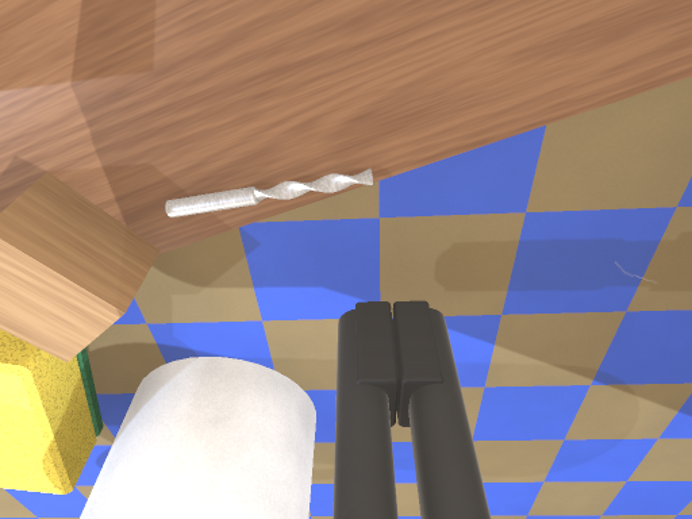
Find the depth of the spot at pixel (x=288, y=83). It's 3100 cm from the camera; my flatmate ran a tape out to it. I think there's been a mix-up: it looks like 10.9 cm, not 3100 cm.
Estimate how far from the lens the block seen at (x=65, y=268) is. Roughly 11.5 cm.
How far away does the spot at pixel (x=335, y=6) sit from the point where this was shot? Roughly 9.9 cm.
